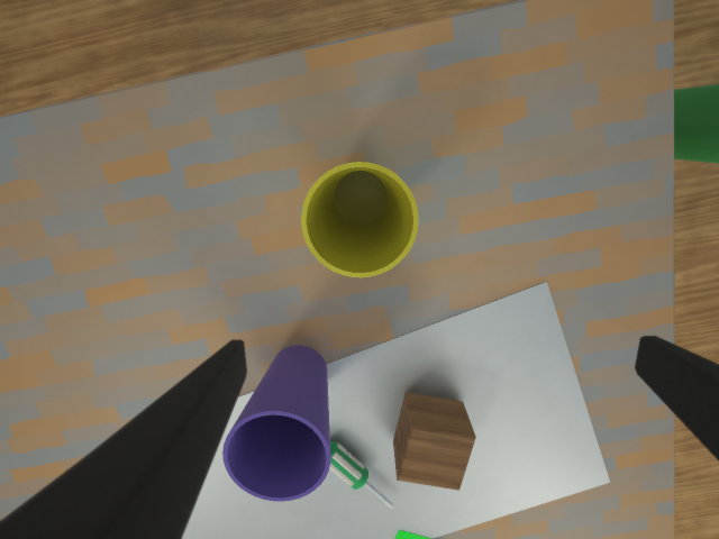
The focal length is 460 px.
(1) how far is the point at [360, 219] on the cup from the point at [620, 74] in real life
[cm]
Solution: 22.1 cm.
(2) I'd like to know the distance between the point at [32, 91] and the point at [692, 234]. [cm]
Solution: 150.8 cm.
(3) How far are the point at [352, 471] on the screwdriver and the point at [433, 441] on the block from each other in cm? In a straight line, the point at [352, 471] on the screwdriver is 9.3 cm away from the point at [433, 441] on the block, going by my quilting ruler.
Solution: 9.3 cm.
